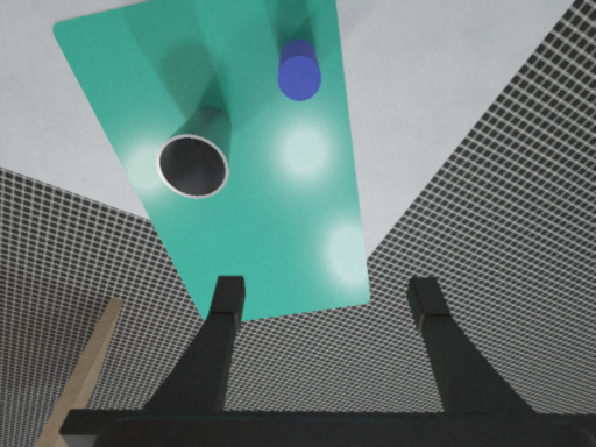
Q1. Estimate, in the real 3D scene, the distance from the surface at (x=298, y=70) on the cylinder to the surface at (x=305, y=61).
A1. roughly 1 cm

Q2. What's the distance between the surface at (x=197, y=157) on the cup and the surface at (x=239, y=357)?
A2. roughly 180.7 cm

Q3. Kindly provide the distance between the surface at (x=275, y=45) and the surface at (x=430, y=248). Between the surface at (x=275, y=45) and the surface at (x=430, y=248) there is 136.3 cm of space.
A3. 136.3 cm

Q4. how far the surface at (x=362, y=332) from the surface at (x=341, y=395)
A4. roughly 60.3 cm

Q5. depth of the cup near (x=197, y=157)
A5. roughly 44 cm

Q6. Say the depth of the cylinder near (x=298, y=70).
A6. roughly 35 cm

